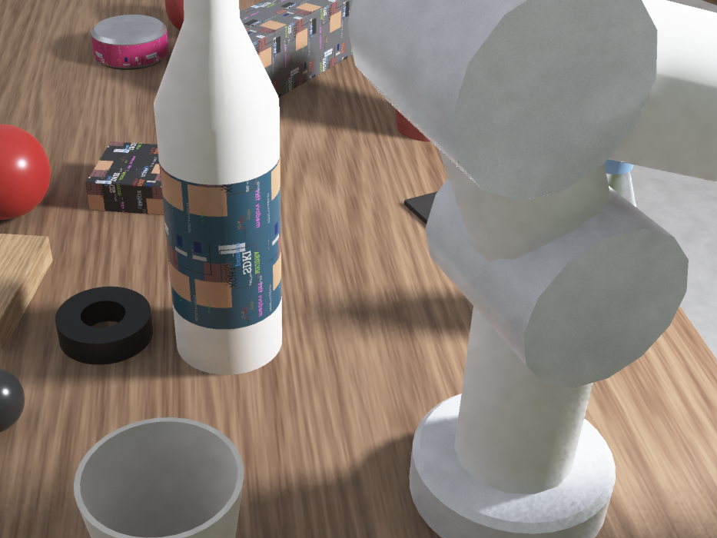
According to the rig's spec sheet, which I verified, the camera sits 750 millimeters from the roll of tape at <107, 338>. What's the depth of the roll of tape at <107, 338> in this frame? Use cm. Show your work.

Distance from the camera = 75.0 cm (from the question)
There's nothing to calculate: the depth is 75.0 cm.
